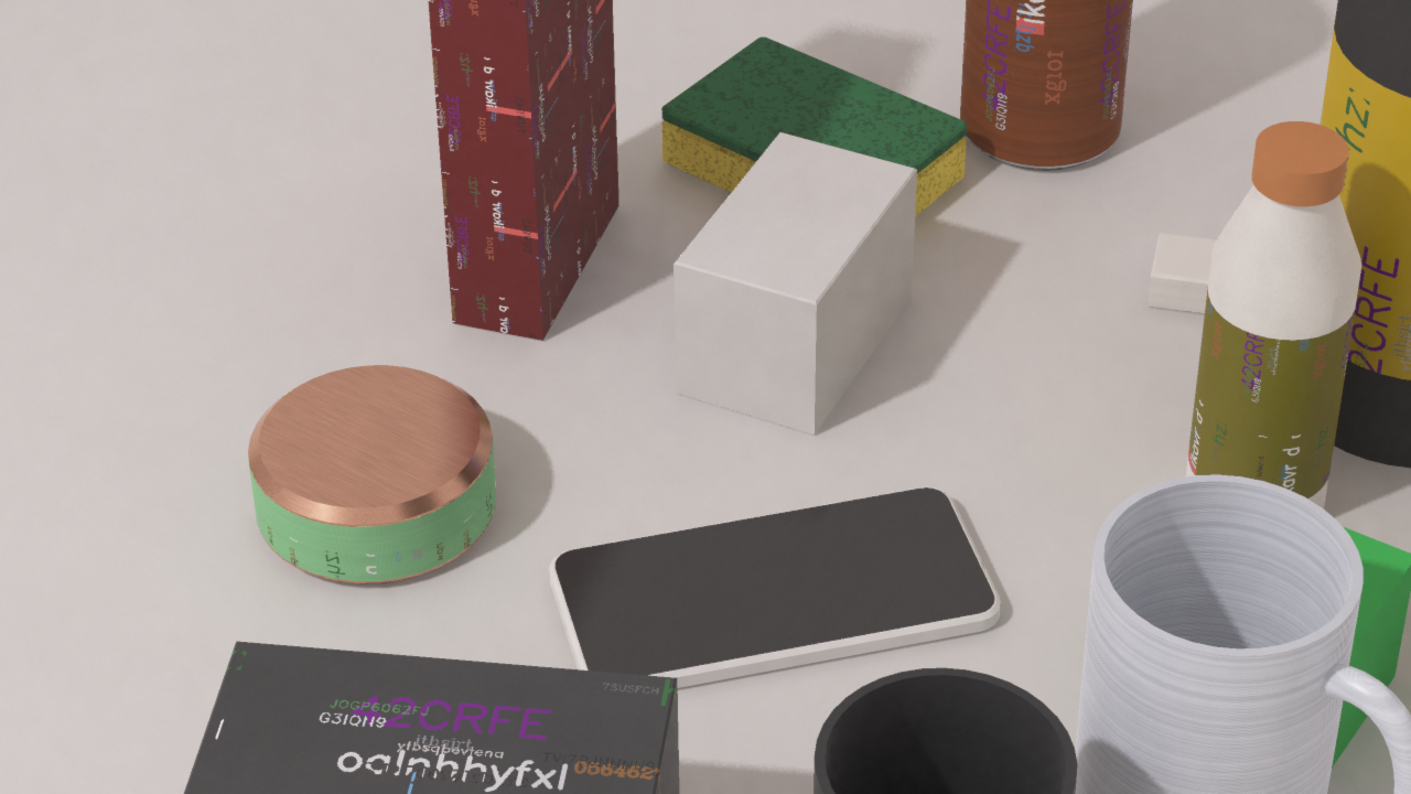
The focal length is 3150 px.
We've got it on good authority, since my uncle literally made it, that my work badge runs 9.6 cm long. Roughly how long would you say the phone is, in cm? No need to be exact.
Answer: 15 cm.
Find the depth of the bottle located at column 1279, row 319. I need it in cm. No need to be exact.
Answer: 104 cm.
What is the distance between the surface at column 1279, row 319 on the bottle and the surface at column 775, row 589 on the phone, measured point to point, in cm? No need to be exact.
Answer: 19 cm.
